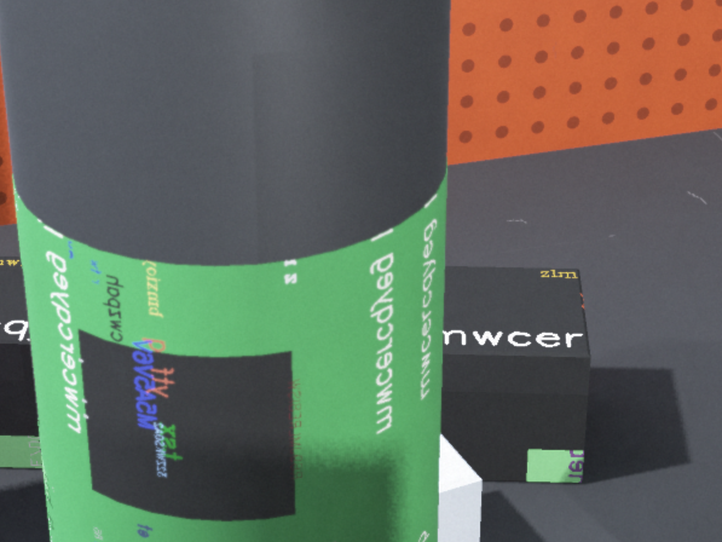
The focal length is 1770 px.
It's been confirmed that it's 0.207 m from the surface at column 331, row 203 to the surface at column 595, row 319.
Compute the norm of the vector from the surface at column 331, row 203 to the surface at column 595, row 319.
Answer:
0.207 m
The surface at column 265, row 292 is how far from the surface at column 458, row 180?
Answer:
0.259 m
